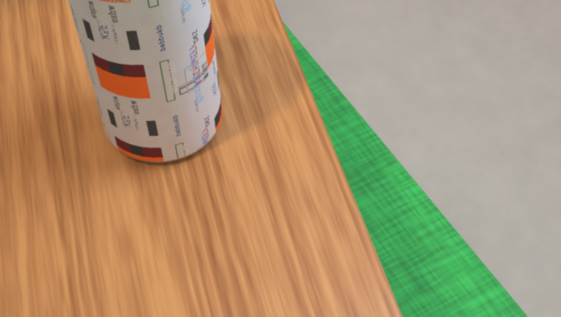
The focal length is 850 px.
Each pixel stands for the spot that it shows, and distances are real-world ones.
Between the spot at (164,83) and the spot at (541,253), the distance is 48 inches.
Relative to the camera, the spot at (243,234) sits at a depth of 17 inches.
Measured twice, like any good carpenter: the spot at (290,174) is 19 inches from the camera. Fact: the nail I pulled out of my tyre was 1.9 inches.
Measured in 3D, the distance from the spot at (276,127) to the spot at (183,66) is 4 inches.
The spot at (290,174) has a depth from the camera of 19 inches.
